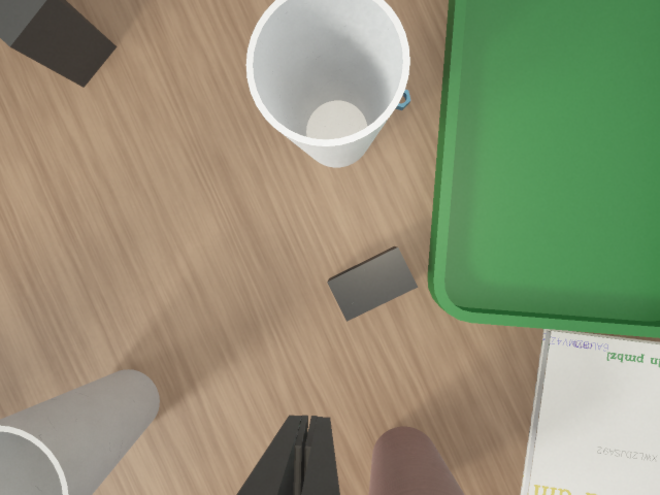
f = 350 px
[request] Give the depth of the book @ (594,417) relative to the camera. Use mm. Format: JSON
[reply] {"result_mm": 252}
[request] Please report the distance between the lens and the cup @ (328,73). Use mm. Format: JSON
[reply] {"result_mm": 226}
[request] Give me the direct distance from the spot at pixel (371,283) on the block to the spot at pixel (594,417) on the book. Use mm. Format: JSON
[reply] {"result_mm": 186}
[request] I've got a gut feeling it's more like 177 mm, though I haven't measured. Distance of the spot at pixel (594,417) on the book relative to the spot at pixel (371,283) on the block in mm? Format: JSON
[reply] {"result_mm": 186}
